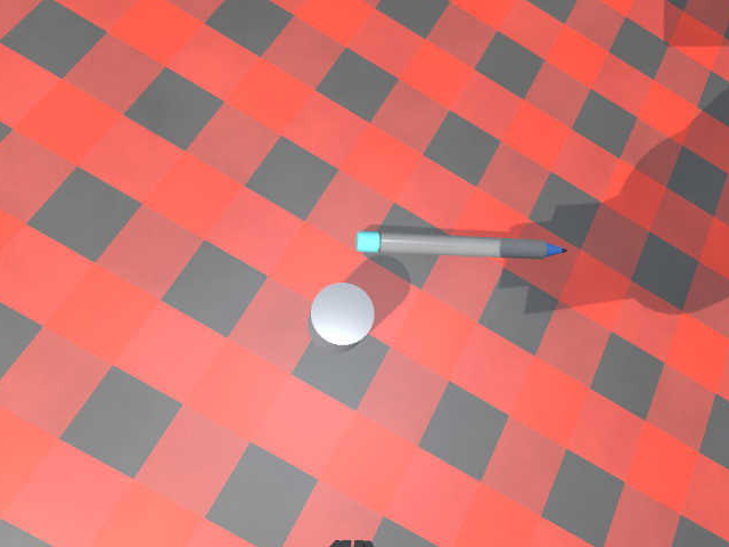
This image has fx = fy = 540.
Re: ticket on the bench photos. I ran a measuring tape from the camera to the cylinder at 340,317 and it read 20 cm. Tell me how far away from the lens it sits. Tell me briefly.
The distance from the camera to the cylinder at 340,317 is 20 cm.
